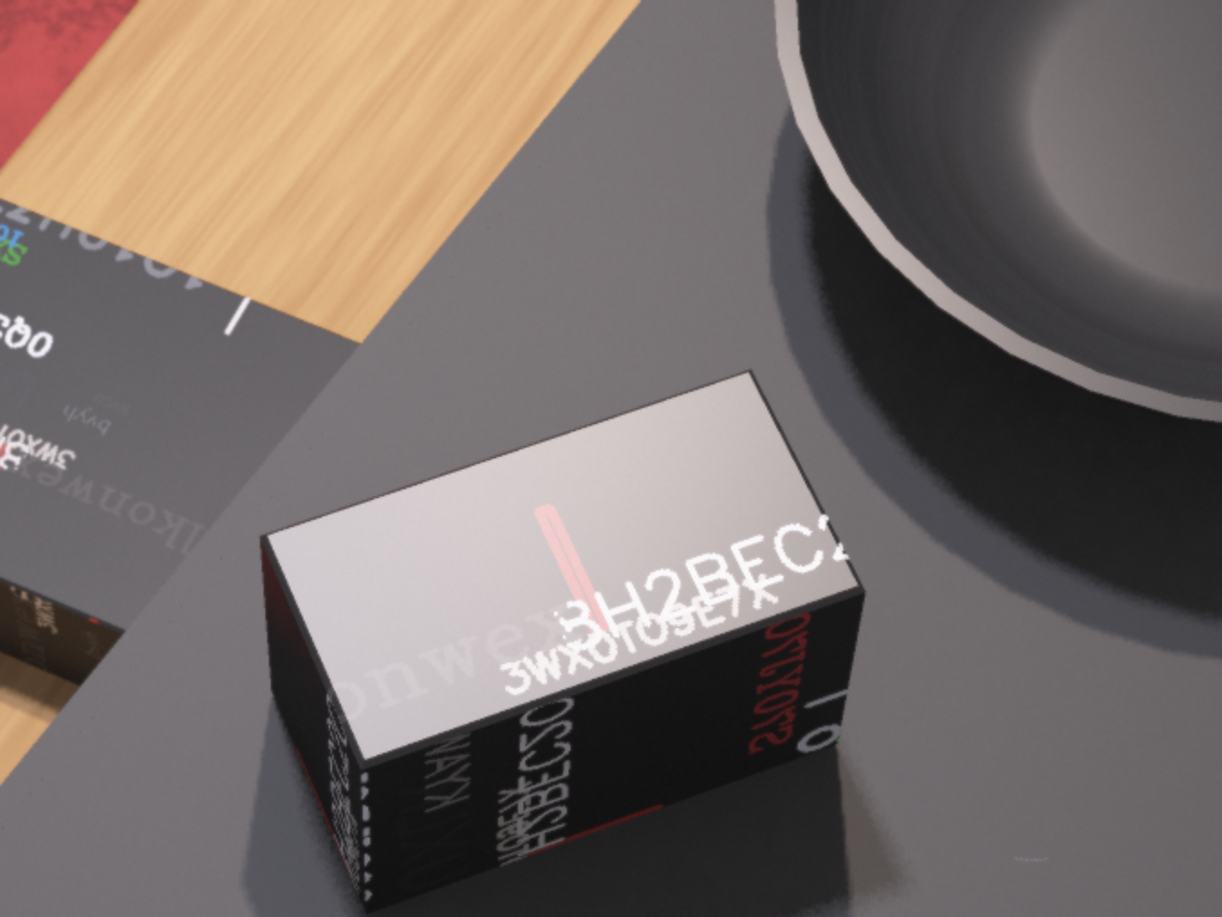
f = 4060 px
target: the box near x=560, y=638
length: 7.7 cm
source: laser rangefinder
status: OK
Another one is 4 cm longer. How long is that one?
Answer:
11.7 cm
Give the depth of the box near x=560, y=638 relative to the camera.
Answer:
49 cm
